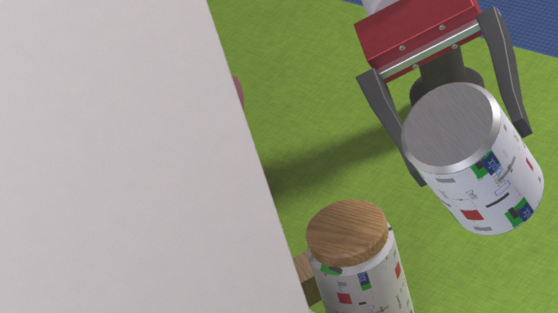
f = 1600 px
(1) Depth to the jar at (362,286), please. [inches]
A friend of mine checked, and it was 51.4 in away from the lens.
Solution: No need to estimate: it's 51.4 in.
